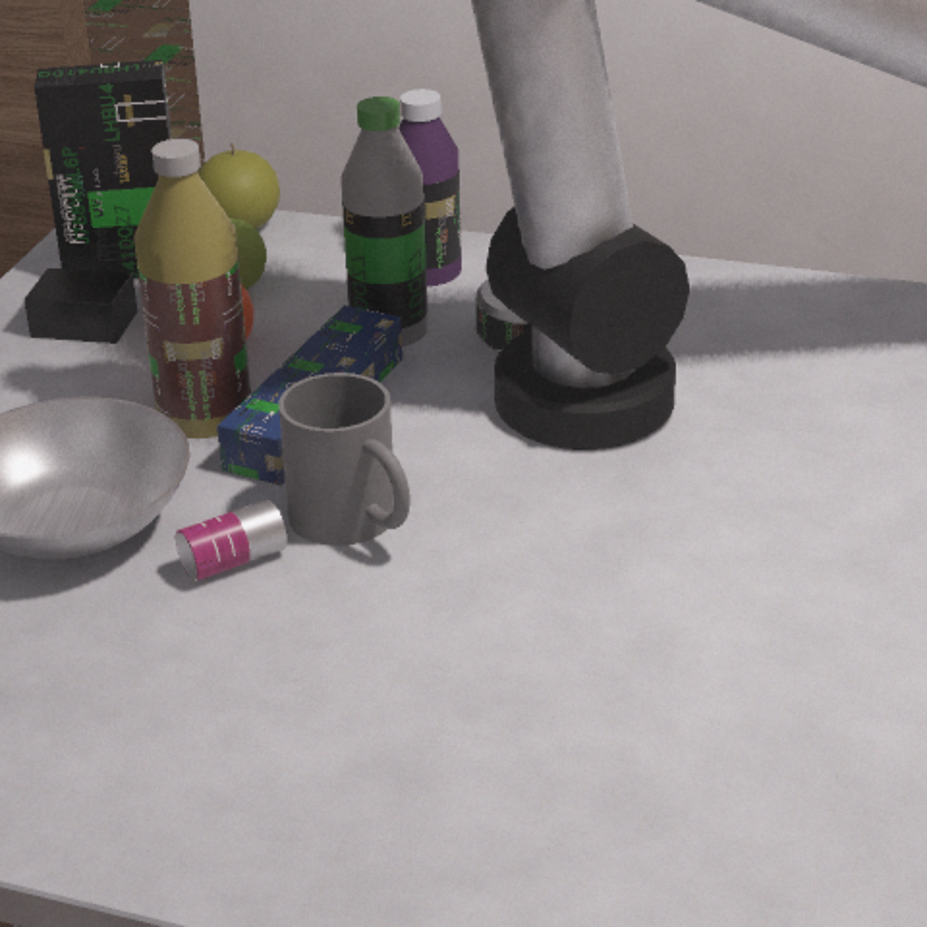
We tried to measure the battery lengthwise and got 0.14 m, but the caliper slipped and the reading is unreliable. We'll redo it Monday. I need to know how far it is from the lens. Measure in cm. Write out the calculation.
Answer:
True size ≈ 6.6 cm
Edge pixels: (181, 556), (283, 522)
Apparent size = √((283 - 181)² + (556 - 522)²) = 108 px
Focal length ≈ 1940 px
Distance = focal length × true size / apparent size = 1940 × 6.6 / 108 = 118.6 cm
